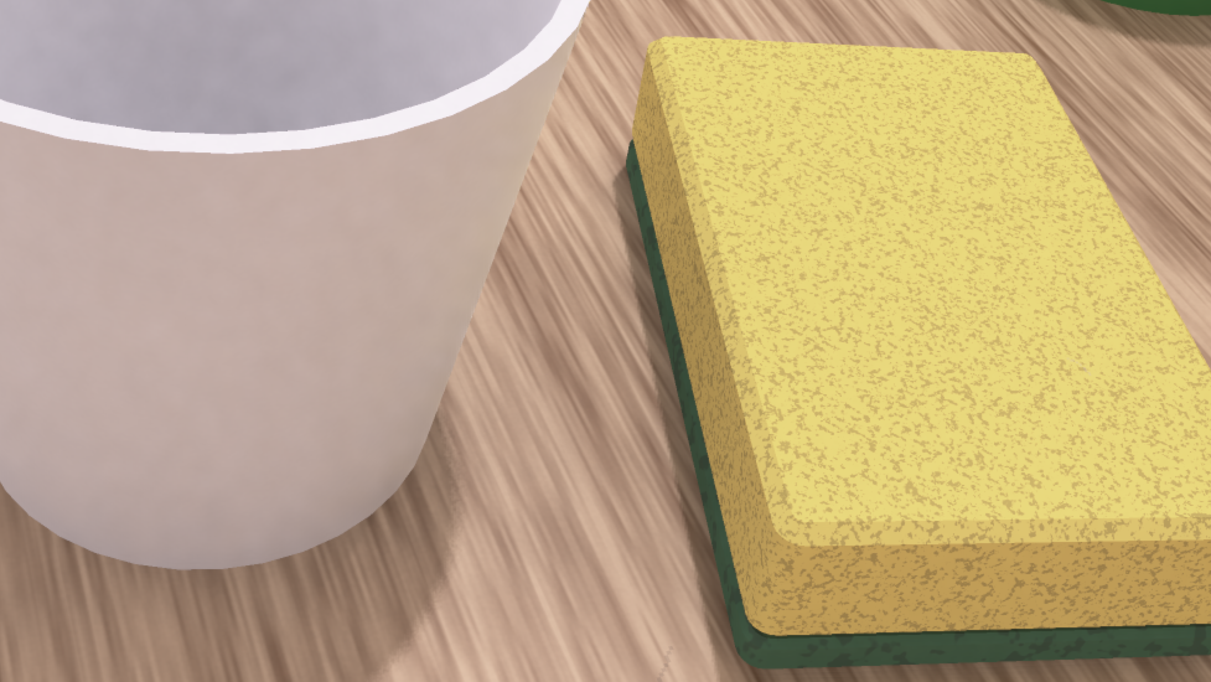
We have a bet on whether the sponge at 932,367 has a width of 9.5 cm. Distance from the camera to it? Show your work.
Physical span: about 7.3 cm
Endpoints: (681, 404), (1167, 294)
Span in the image = sqrt((1167 - 681)^2 + (404 - 294)^2) = 498 px
Focal length: about 1730 px
Depth = focal length * physical span / span in the image = 1730 * 7.3 / 498 = 25.4 cm
